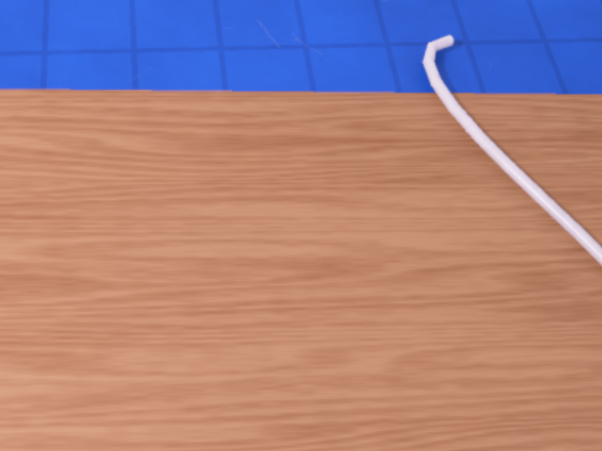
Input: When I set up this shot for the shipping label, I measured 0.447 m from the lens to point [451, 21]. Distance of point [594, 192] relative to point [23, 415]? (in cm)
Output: 30.7 cm
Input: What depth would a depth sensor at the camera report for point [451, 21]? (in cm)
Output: 44.7 cm
